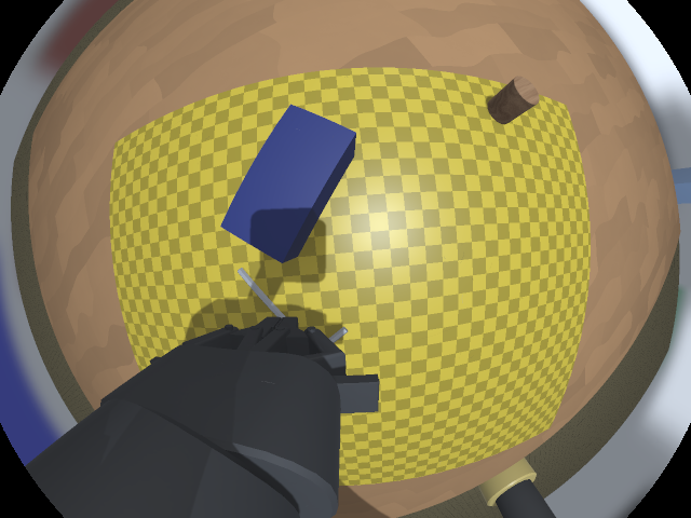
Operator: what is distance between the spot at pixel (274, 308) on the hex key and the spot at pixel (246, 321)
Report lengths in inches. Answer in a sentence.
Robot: The distance is about 1.1 inches.
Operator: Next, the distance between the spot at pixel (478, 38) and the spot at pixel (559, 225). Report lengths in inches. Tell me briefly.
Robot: Approximately 7.8 inches.
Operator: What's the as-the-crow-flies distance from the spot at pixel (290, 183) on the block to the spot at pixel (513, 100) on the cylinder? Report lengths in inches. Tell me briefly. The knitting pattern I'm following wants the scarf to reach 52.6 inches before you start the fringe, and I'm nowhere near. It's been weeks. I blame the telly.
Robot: 6.5 inches or so.
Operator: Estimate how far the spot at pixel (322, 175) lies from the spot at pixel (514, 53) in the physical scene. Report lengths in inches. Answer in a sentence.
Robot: It's about 10.2 inches.
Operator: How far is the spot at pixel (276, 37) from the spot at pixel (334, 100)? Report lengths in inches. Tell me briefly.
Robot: Around 3.9 inches, point to point.
